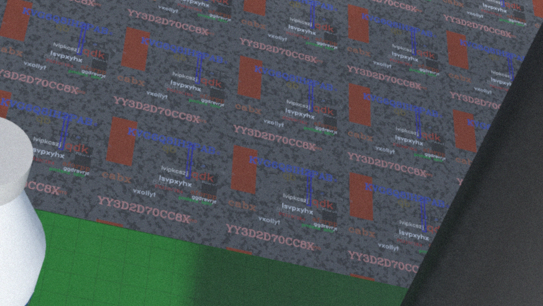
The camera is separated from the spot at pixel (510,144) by 295 mm.
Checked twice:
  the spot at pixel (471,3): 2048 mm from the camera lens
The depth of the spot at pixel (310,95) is 1791 mm.
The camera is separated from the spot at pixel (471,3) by 2048 mm.
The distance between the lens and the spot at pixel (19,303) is 447 mm.
